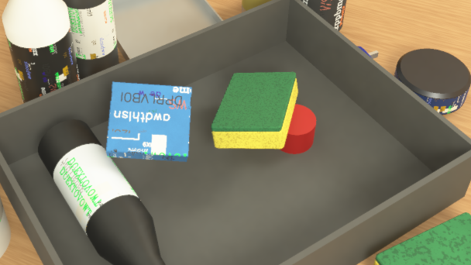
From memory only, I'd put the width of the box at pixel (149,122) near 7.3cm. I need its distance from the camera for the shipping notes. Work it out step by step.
Actual span ≈ 7.8 cm
Opposite edges: (109, 119), (189, 124)
Span in pixels = sqrt((189 - 109)^2 + (124 - 119)^2) = 80 px
Focal length ≈ 700 px
Depth = focal length * actual span / span in pixels = 700 * 7.8 / 80 = 68.2 cm
